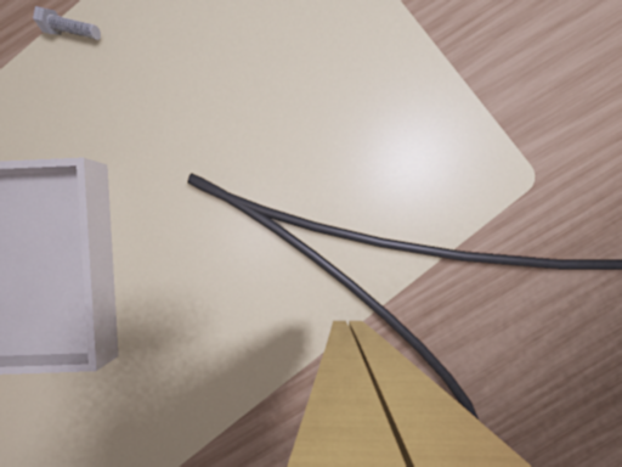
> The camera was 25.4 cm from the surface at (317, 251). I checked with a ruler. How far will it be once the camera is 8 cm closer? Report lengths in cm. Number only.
17.4
